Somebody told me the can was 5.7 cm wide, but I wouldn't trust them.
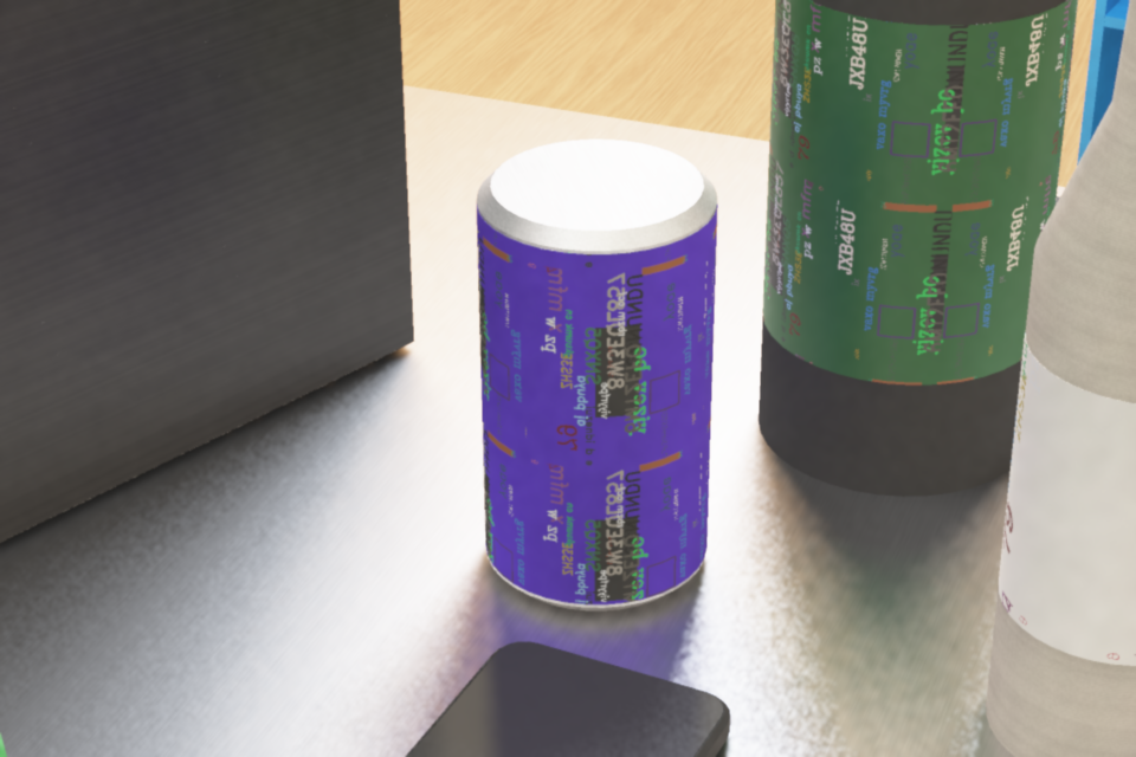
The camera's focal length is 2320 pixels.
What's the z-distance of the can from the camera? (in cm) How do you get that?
Real span ≈ 6.4 cm
Opposite edges: (481, 375), (711, 375)
Apparent span = 711 − 481 = 230 px
Depth = focal length × real span ÷ apparent span = 2320 × 6.4 ÷ 230 = 64.6 cm
